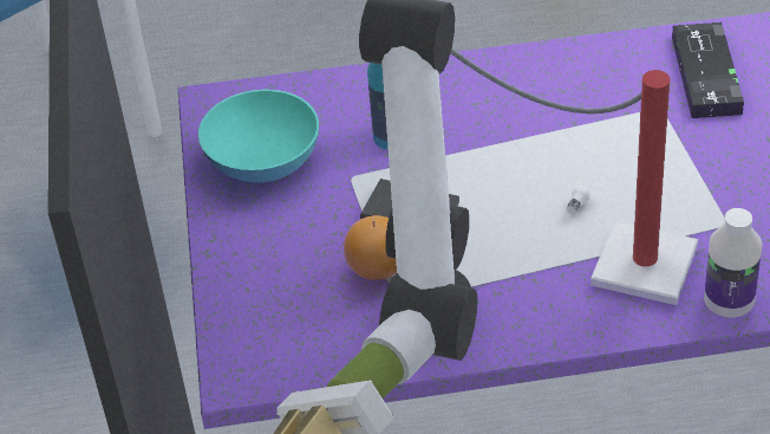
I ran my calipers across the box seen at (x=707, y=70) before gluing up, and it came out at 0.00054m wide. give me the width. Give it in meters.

That 0.00054m doesn't fit this picture. I'd estimate 0.07m.

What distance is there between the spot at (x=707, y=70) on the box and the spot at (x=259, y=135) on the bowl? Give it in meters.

I get 0.58m.

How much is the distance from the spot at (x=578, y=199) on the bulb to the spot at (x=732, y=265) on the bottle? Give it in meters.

Straight line: 0.25m.

